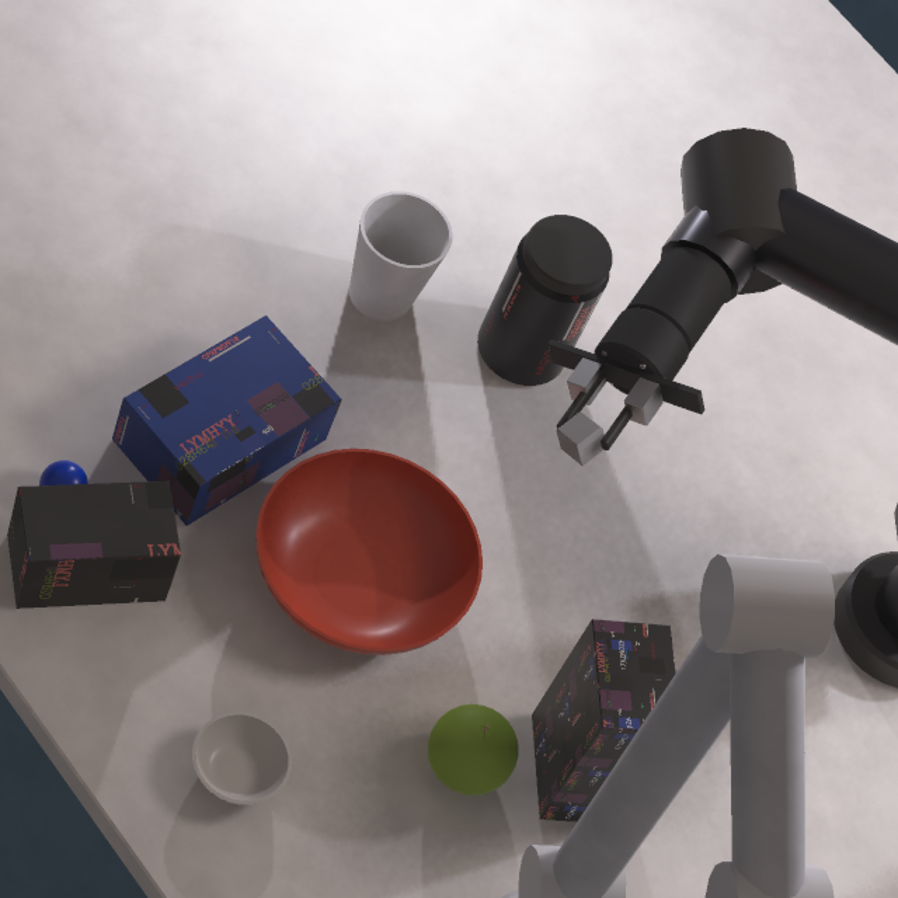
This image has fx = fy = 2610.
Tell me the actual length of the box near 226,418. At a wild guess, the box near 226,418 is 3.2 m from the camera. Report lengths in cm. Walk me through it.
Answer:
Depth ≈ 216.4 cm
Edge pixels: (140, 471), (311, 365)
Size in pixels = √((311 - 140)² + (471 - 365)²) = 201 px
Actual size = depth · size in pixels / focal length = 216.4 · 201 / 2610 = 16.7 cm
